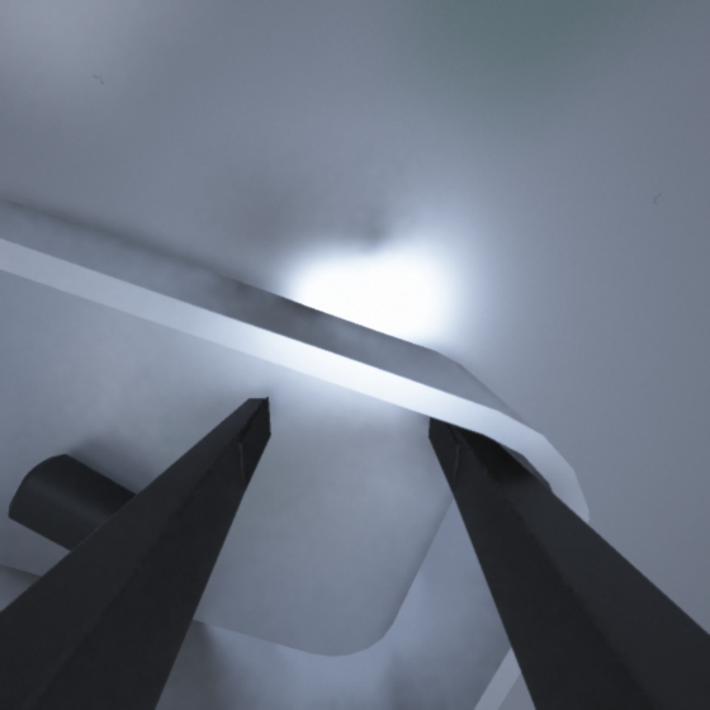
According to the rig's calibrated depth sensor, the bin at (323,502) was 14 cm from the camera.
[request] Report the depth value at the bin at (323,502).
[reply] 14 cm
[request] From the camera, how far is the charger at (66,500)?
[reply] 12.1 cm
